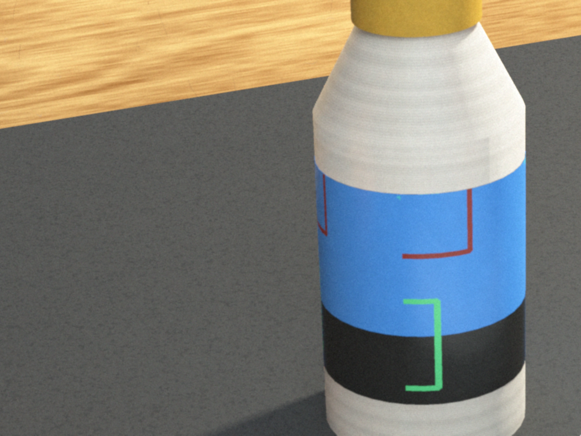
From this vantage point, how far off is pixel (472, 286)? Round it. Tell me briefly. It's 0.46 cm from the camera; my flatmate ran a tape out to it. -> That 0.46 cm doesn't fit this picture. I'd estimate 0.46 meters.
